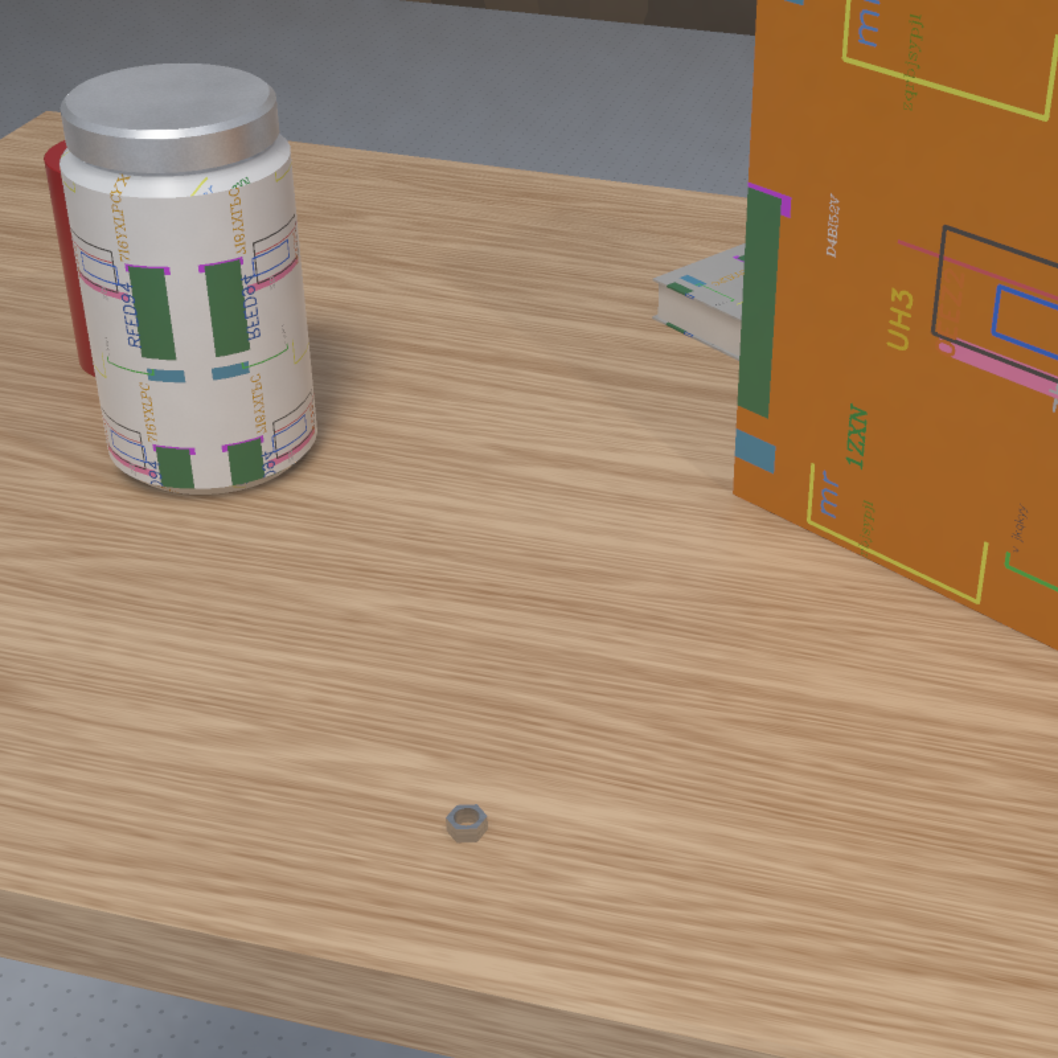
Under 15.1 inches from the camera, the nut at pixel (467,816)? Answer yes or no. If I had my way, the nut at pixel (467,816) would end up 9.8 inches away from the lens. no
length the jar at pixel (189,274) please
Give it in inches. 5.6 inches
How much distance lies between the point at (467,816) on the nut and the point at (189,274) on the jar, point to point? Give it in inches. 8.1 inches
